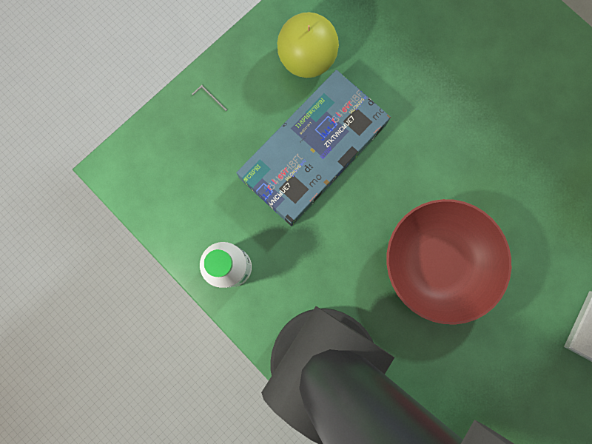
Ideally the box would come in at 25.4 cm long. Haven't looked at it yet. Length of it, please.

approximately 19.4 cm

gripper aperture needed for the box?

approximately 9.9 cm

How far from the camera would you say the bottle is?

approximately 50.7 cm

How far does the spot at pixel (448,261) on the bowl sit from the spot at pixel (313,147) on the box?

approximately 23.4 cm

